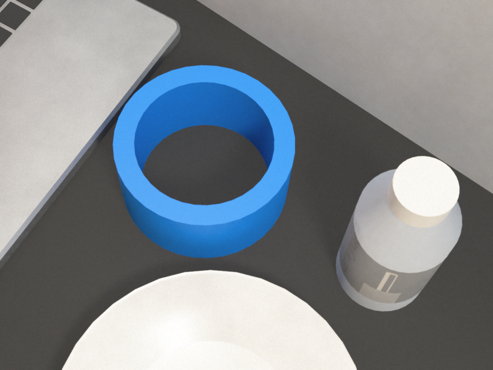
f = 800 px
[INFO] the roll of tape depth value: 18.5 inches.
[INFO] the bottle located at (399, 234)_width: 2 inches.
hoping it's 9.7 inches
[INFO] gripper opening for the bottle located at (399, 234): 2 inches.
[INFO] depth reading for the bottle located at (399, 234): 14.5 inches.
